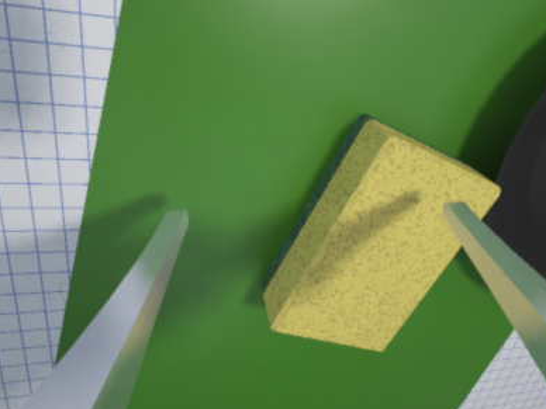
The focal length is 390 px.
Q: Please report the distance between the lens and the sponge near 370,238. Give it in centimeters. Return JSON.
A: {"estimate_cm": 15.4}
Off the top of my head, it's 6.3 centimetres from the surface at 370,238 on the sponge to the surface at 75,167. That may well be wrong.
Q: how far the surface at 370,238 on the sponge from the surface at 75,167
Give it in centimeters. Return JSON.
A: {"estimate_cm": 11.4}
